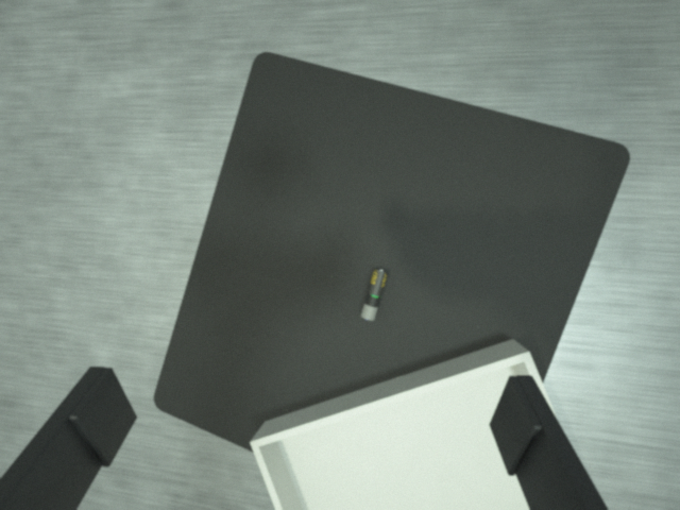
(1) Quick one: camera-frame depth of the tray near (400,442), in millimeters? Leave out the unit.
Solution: 344
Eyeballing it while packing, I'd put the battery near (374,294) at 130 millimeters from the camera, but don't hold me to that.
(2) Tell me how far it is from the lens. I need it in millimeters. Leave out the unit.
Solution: 334
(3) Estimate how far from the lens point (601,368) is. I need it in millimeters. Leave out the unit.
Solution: 316
